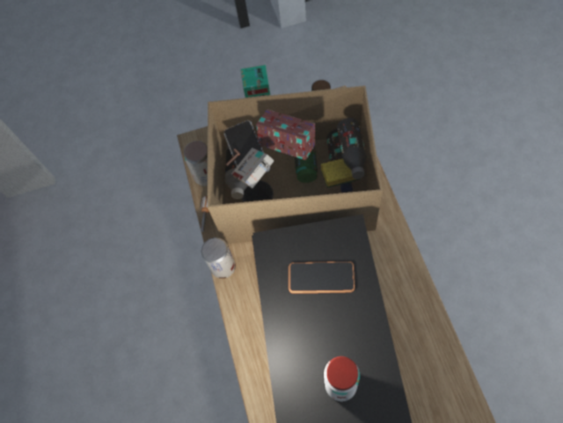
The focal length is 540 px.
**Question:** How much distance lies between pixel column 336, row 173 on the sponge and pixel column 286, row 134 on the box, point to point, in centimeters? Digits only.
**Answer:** 16.4

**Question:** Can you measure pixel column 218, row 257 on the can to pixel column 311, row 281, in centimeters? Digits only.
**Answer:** 24.4

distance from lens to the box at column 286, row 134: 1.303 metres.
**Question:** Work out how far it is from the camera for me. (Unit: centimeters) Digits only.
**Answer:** 130.3

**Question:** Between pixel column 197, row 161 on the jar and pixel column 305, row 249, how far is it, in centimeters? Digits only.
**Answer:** 38.9

